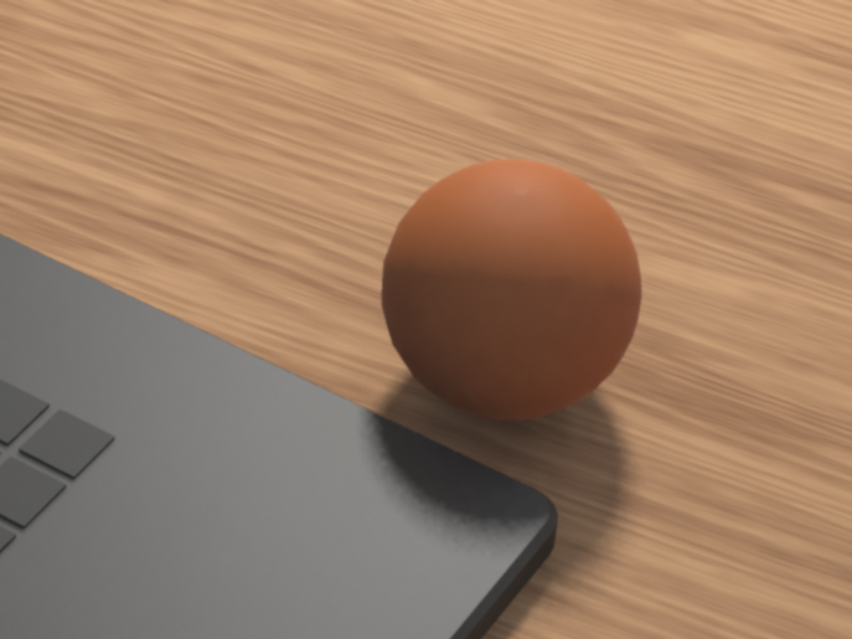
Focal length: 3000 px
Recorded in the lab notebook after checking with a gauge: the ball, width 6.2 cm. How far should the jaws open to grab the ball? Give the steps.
Actual size = 6.2 cm (as stated)
So the width is 6.2 cm.
